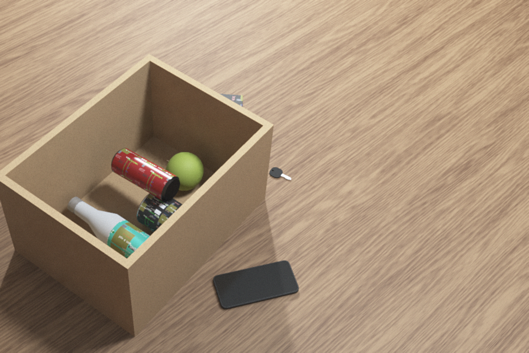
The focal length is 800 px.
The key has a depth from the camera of 1.68 m.
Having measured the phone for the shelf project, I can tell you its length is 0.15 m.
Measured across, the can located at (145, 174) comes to 0.05 m.
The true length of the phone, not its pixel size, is 0.15 m.
